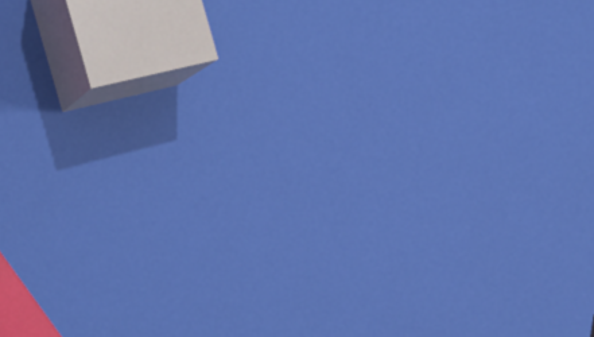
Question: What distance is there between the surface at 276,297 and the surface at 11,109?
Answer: 9.9 centimeters

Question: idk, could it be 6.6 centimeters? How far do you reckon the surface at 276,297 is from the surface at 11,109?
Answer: 9.9 centimeters

